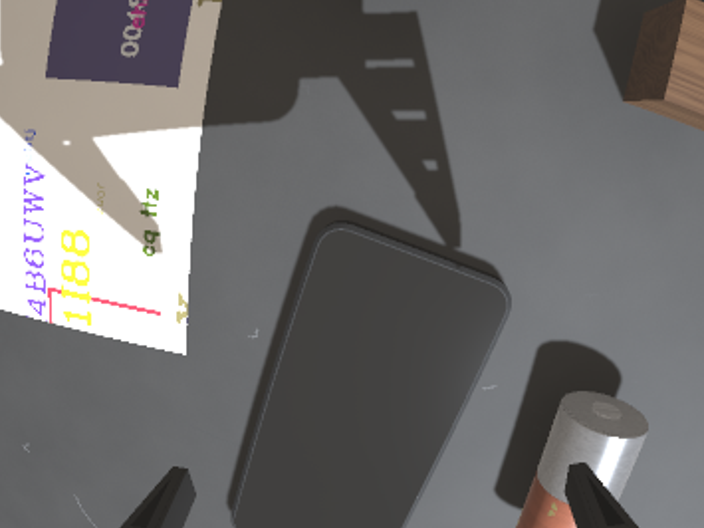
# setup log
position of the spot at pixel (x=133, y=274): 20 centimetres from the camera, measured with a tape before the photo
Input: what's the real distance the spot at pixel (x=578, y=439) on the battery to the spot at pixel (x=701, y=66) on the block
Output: approx. 12.6 centimetres
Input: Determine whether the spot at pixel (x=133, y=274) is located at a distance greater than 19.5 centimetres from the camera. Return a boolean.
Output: true
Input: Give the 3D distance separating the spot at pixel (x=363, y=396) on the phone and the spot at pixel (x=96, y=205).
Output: approx. 12.2 centimetres
